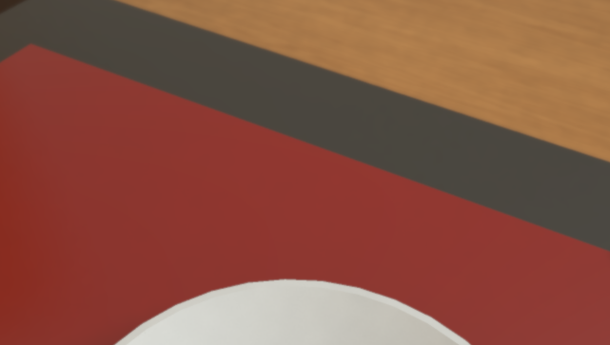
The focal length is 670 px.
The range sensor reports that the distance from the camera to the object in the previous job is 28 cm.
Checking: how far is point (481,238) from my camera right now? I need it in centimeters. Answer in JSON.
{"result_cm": 31}
